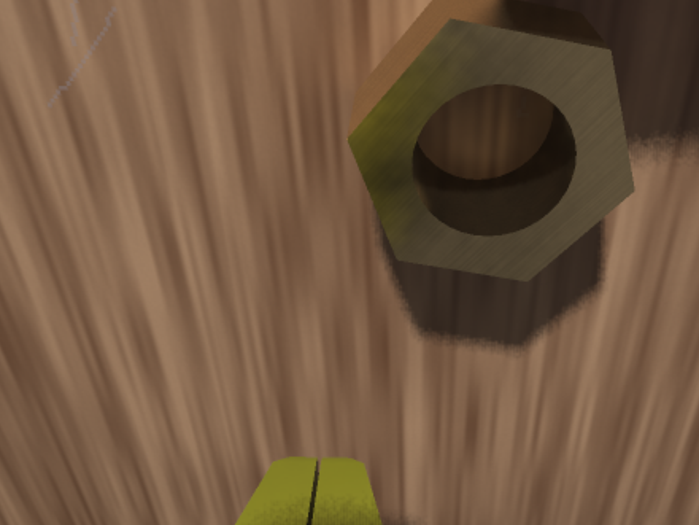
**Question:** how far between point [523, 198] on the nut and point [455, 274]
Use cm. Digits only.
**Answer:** 2.7

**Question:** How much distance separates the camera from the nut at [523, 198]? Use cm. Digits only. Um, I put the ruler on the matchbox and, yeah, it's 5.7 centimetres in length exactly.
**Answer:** 11.6

